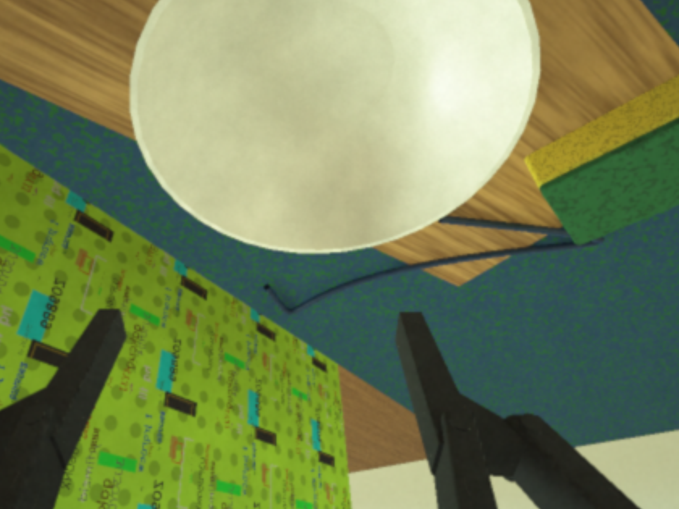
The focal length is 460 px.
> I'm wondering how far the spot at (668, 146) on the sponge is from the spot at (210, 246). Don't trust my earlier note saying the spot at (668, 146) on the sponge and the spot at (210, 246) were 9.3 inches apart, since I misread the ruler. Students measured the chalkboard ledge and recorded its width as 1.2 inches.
around 11.6 inches
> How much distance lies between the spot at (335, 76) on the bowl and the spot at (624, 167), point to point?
around 6.8 inches
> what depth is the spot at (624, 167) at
around 11.1 inches
